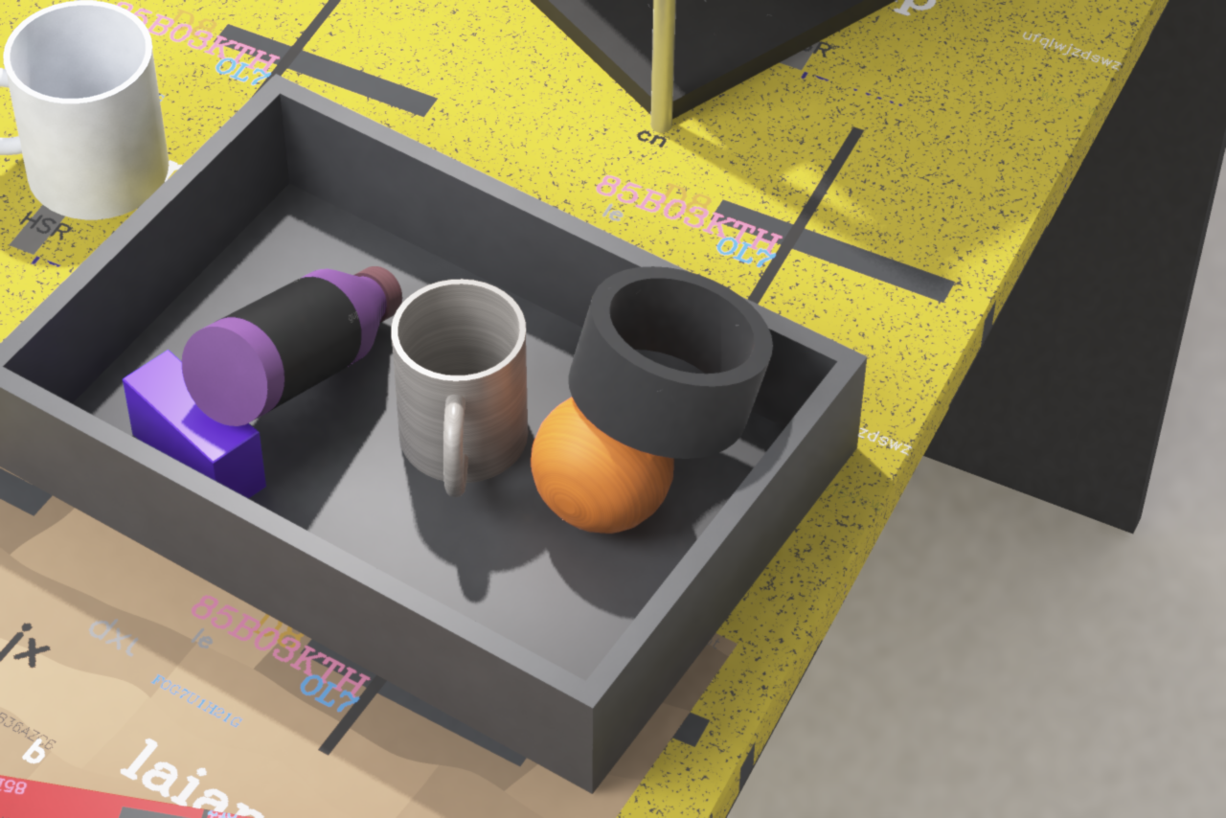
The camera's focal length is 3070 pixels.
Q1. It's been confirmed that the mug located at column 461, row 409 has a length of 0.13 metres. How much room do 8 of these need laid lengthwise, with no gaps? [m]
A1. 1.04 metres

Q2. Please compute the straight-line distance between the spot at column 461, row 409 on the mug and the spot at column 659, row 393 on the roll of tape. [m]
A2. 0.12 metres

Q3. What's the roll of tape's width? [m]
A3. 0.11 metres

